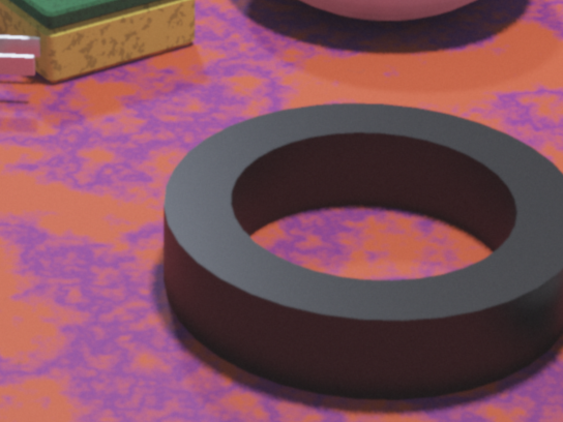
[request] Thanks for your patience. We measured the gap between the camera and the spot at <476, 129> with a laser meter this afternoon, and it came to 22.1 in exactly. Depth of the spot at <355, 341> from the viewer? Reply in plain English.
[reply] 19 in from the camera.
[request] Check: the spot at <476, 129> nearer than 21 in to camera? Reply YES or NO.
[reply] NO
